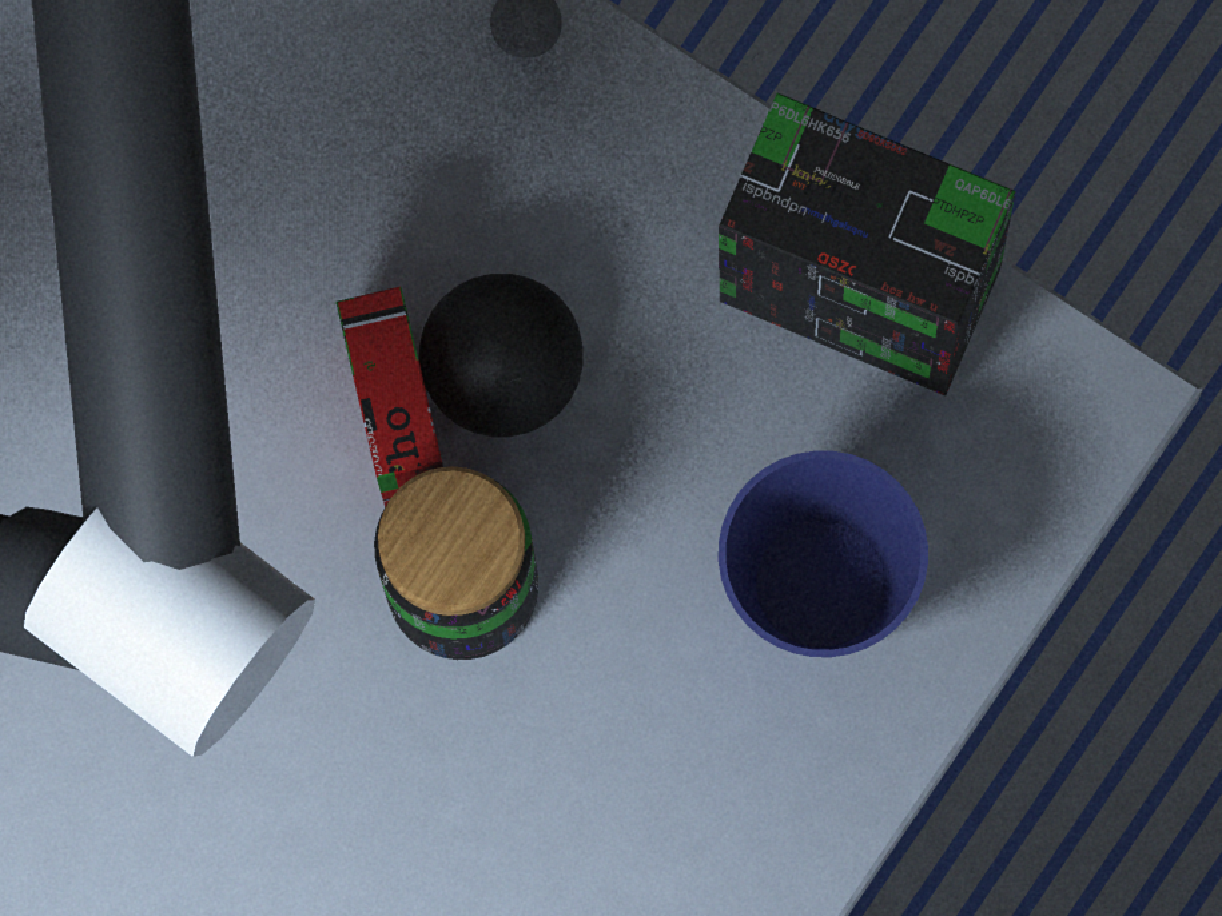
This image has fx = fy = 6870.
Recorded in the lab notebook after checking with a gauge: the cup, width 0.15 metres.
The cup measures 0.15 metres across.
